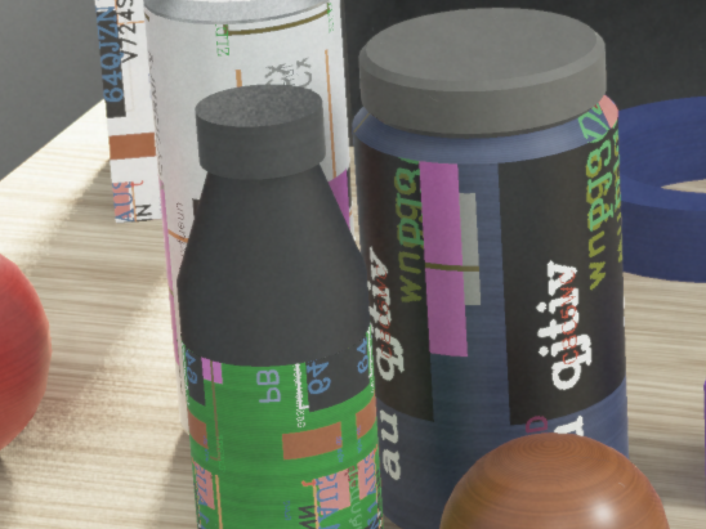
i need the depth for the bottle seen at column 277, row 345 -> 77.2 cm.
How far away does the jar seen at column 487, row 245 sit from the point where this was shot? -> 82.1 cm.
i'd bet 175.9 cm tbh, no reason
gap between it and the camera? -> 82.1 cm.
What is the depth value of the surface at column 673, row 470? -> 90.1 cm.
